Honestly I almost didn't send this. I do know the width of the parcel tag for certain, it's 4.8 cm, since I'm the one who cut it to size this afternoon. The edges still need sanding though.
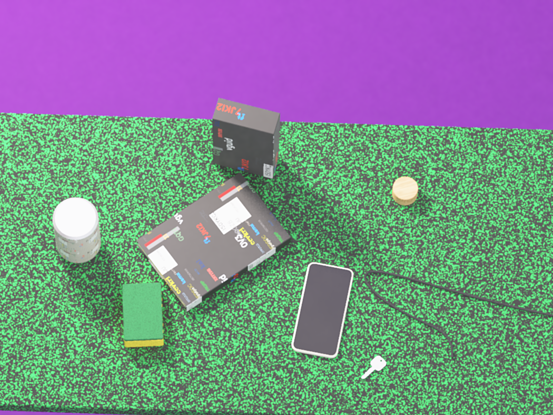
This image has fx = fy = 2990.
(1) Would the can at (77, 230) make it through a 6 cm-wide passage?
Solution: nope
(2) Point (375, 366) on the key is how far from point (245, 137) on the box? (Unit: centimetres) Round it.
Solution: The straight-line distance between point (245, 137) on the box and point (375, 366) on the key is 43 cm.
